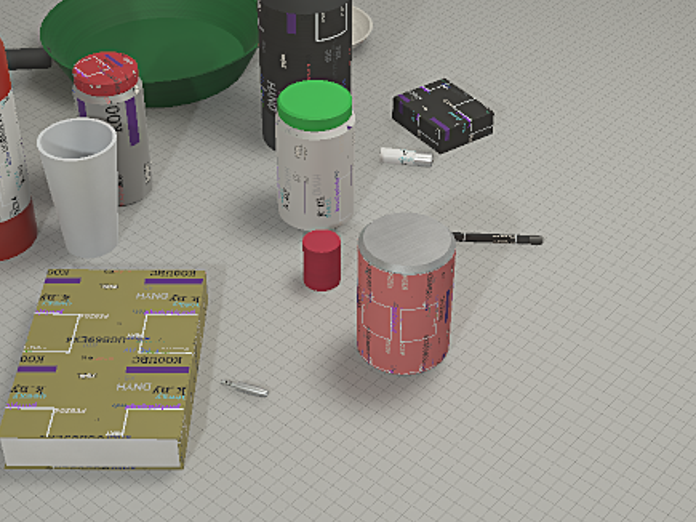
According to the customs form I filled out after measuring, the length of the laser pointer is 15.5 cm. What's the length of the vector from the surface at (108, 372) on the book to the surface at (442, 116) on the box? 45.7 cm
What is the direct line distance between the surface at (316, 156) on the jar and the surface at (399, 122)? 21.9 cm
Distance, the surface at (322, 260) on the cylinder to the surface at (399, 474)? 21.5 cm
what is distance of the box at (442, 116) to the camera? 124.1 cm
